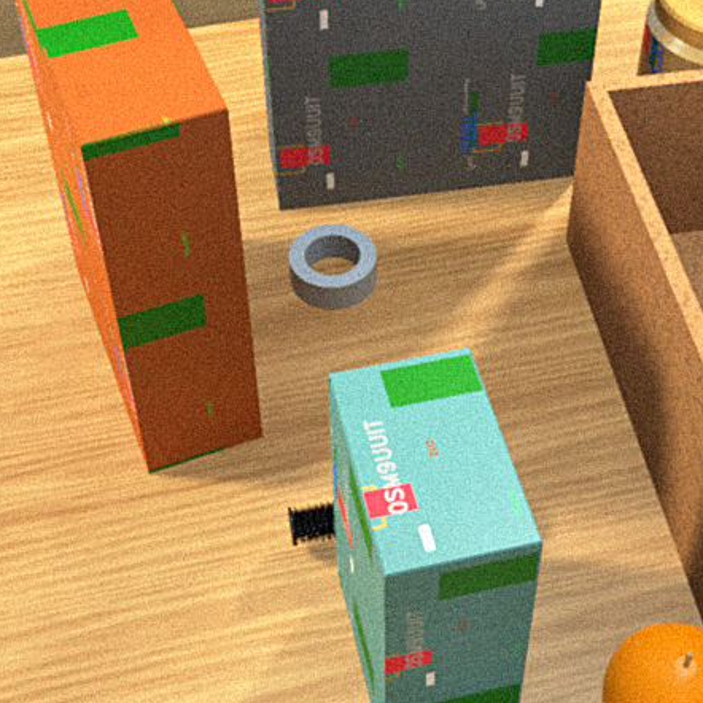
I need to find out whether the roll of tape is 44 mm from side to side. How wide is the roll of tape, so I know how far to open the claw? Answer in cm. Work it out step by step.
Depth ≈ 79.2 cm
Edges: (290, 267), (376, 267)
Size in pixels = 376 − 290 = 86 px
Focal length ≈ 1400 px
Real size = depth × size in pixels / focal length = 79.2 × 86 / 1400 = 4.9 cm
